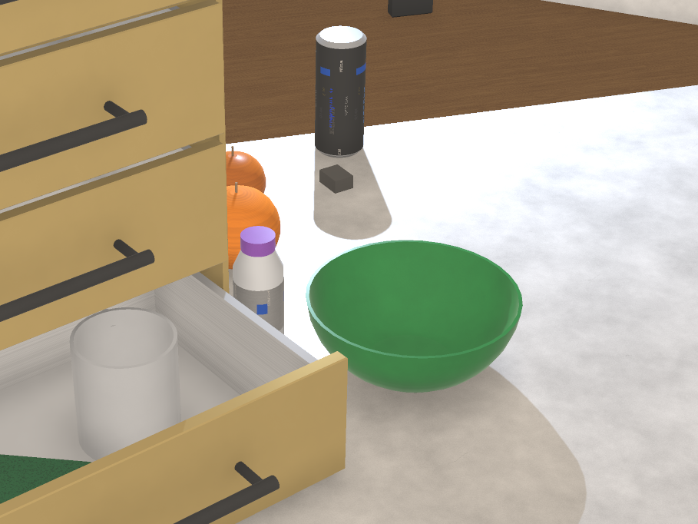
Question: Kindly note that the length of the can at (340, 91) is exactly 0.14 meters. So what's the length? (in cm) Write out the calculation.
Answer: True size = 14.0 cm, as given
Answer: 14.0 cm
